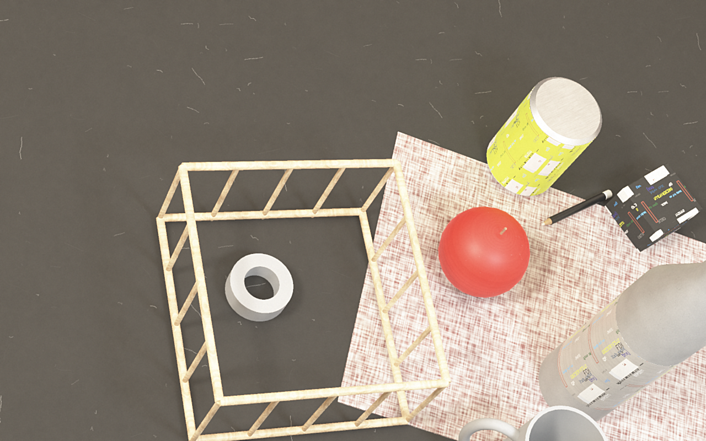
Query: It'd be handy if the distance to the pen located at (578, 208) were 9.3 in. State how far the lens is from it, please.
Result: 53.6 in
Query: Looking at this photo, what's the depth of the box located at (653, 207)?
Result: 53.2 in
